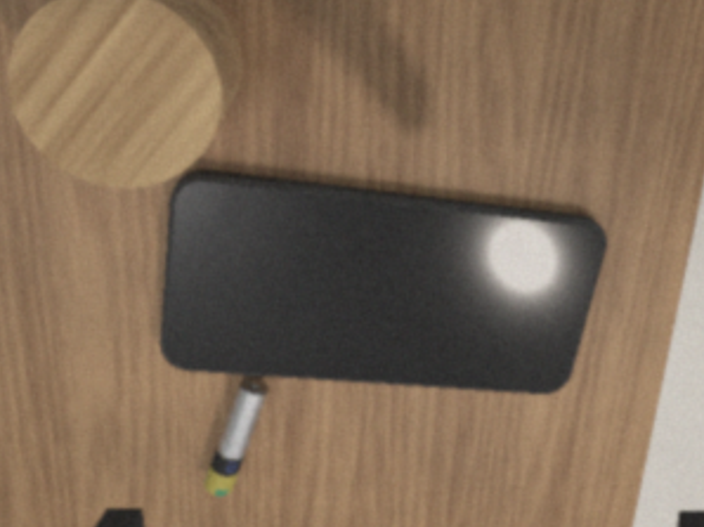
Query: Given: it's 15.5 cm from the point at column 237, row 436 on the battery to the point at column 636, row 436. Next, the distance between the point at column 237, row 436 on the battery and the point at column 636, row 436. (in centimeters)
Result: 15.5 cm.
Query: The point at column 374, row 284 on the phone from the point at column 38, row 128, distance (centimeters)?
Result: About 11.1 cm.
